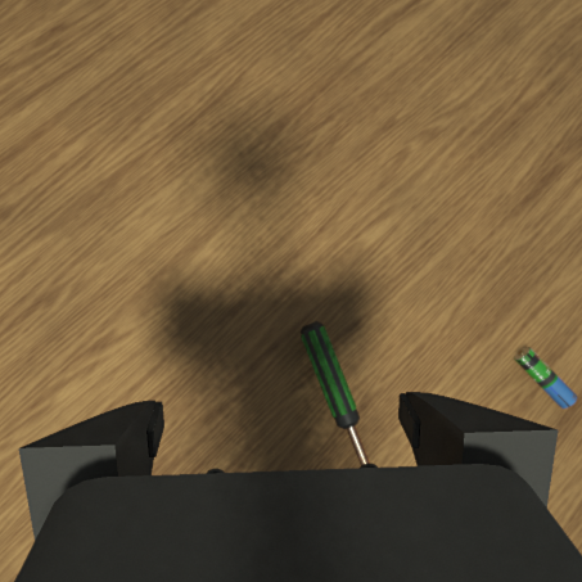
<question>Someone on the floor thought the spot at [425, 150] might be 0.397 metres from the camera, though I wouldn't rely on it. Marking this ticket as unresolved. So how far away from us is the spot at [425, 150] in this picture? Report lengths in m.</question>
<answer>It's 0.44 metres away.</answer>
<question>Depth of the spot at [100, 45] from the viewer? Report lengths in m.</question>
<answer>The depth is 0.397 metres.</answer>
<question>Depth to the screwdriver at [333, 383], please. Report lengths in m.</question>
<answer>Around 0.377 metres.</answer>
